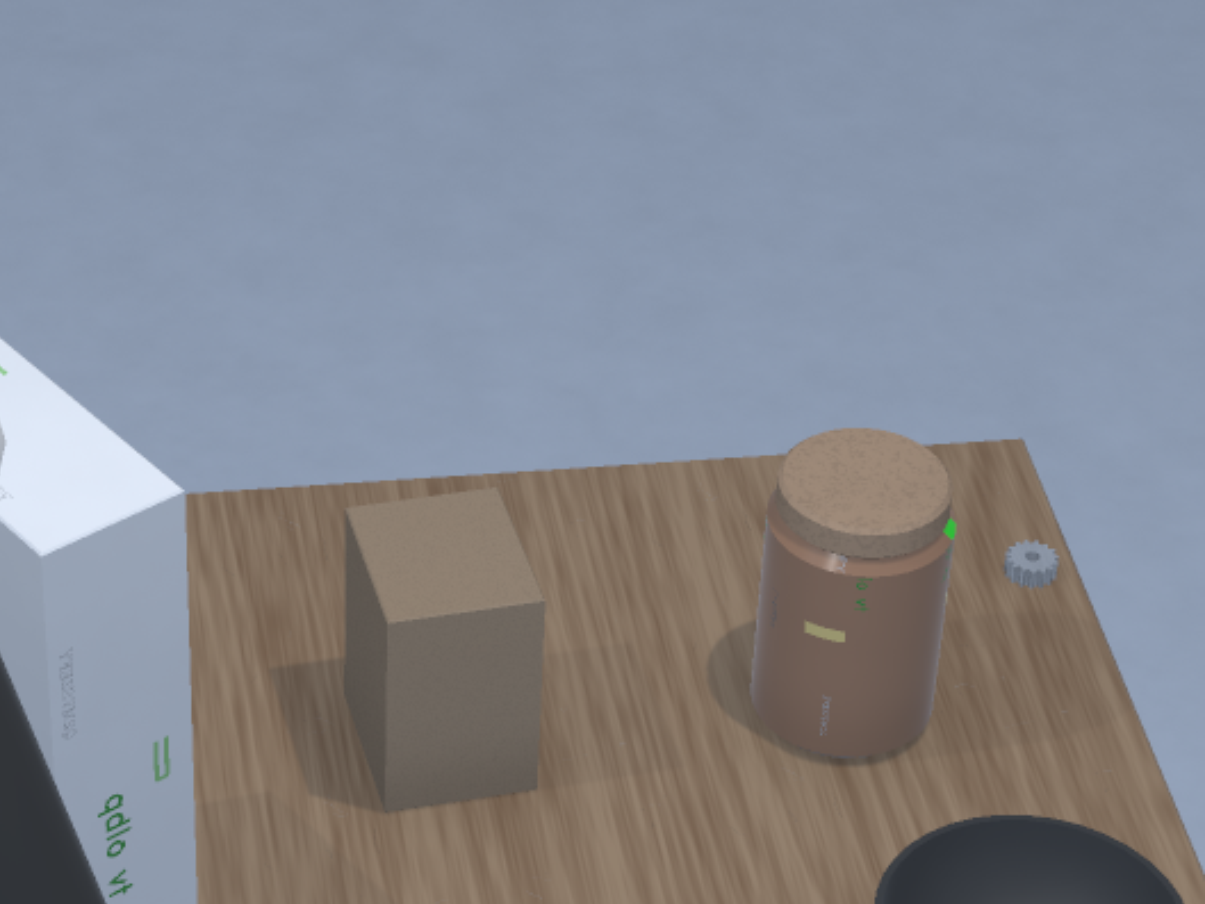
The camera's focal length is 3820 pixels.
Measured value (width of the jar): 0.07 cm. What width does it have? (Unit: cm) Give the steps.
0.07 cm can't be right, so I'll go by the picture.
Depth ≈ 150.4 cm
Edge pixels: (762, 581), (943, 604)
Size in the image = √((943 - 762)² + (604 - 581)²) = 182 px
Actual size = depth × size in the image / focal length = 150.4 × 182 / 3820 = 7.2 cm
